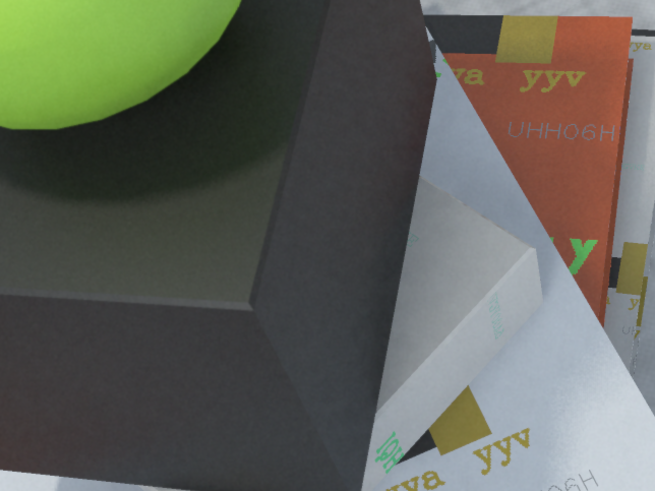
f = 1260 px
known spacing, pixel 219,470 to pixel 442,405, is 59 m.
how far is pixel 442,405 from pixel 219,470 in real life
About 59 millimeters, going by the photo. Is 59 m a typo?
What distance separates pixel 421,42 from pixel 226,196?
103 millimeters
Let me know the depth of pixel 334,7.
213 millimeters
